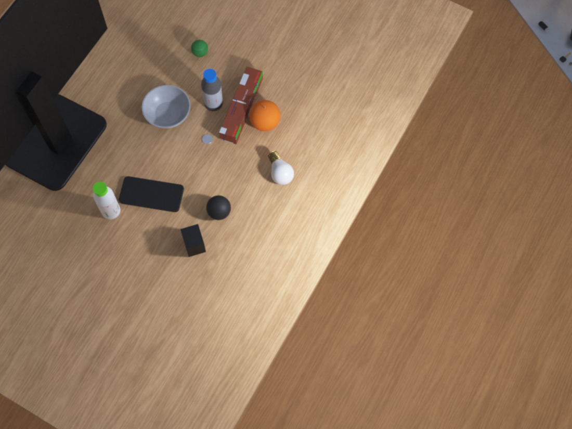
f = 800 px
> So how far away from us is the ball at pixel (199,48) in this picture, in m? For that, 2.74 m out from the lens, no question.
2.74 m
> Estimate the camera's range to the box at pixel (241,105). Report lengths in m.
2.66 m
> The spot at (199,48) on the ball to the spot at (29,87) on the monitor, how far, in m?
0.66 m
